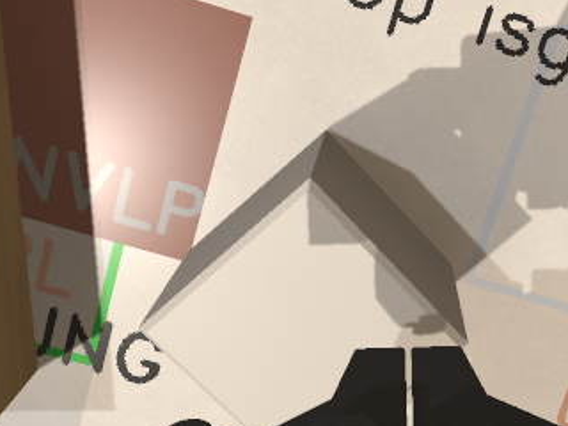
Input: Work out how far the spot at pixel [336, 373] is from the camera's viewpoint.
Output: around 137 millimeters
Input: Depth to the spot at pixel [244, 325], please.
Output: around 136 millimeters
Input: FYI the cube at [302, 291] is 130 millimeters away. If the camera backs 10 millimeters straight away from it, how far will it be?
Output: 140 millimeters
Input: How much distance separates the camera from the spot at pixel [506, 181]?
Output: around 158 millimeters
